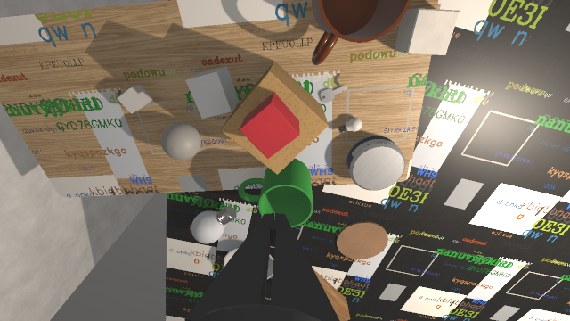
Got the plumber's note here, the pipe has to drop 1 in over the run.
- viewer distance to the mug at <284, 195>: 17.8 in
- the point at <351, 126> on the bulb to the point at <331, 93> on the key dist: 2.2 in
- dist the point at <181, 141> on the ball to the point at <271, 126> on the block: 6.6 in
